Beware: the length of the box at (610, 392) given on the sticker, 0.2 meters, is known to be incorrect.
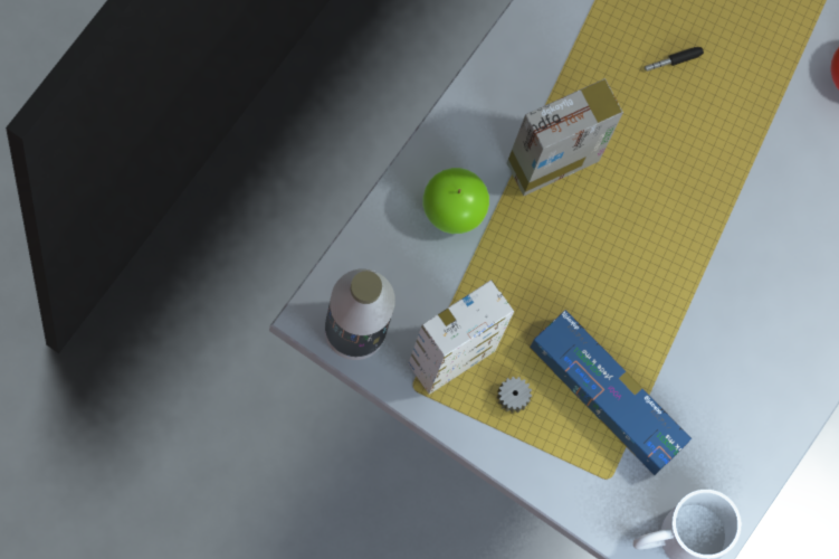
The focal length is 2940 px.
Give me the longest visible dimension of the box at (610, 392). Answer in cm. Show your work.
Distance ≈ 299.0 cm
Opposite edges: (547, 328), (672, 456)
Size in the image = √((672 − 547)² + (456 − 328)²) = 179 px
Physical size = distance × size in the image ÷ focal length = 299.0 × 179 ÷ 2940 = 18.2 cm
